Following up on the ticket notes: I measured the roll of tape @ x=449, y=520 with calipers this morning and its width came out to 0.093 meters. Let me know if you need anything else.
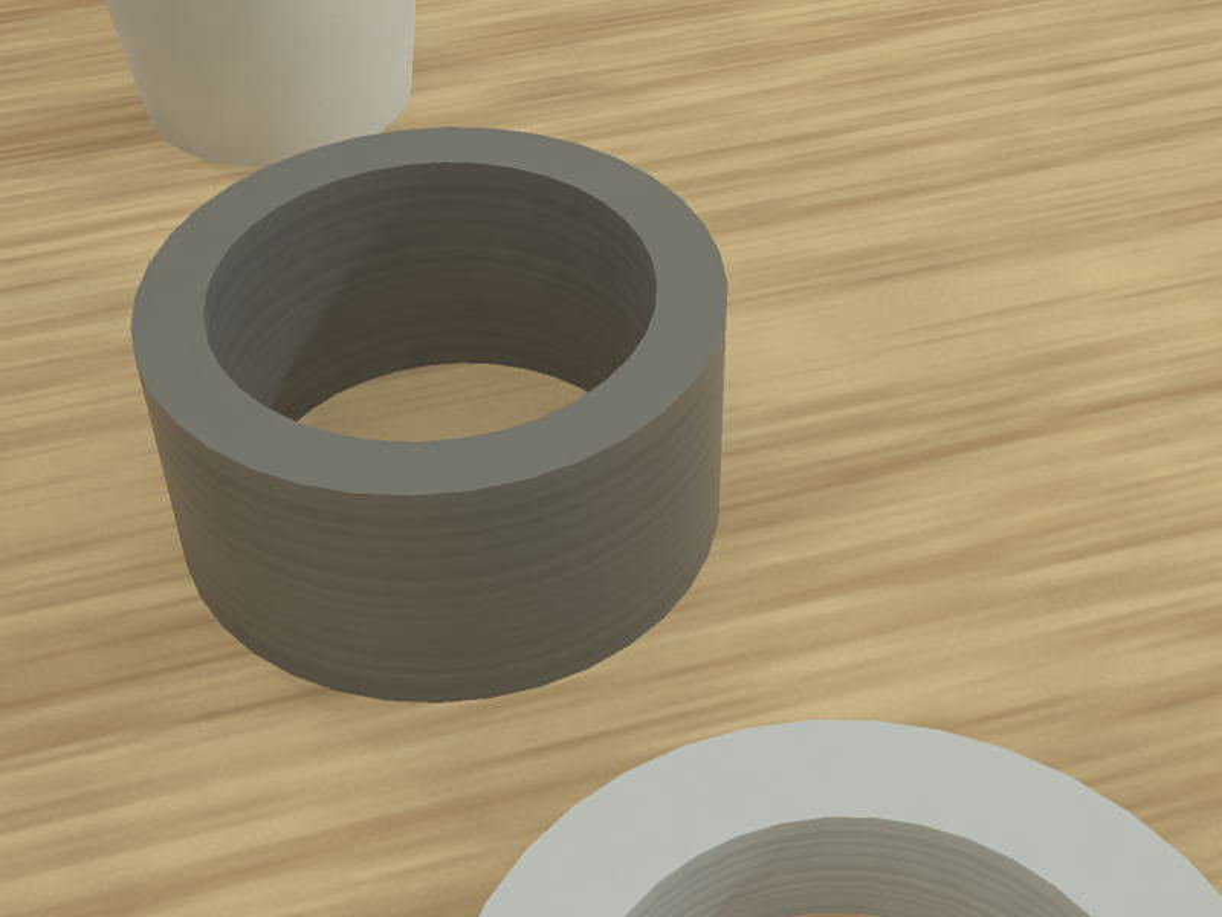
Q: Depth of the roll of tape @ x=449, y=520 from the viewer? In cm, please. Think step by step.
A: Physical span = 9.3 cm, as given
Endpoints: (148, 414), (721, 414)
Apparent span = 721 - 148 = 573 px
Focal length ≈ 1810 px
Depth = focal length · physical span / apparent span = 1810 · 9.3 / 573 = 29.4 cm
